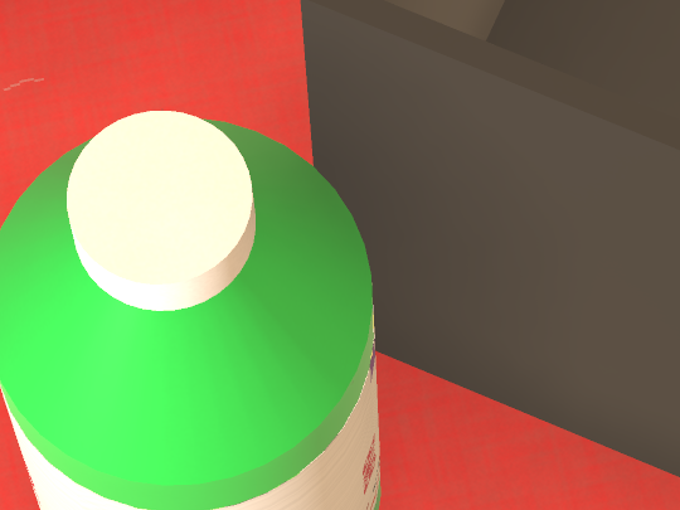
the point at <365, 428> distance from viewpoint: 29.3 inches
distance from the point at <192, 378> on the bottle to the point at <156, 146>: 1.7 inches
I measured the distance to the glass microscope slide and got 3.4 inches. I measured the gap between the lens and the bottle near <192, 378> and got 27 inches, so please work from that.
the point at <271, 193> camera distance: 27.4 inches
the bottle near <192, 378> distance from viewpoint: 27 inches
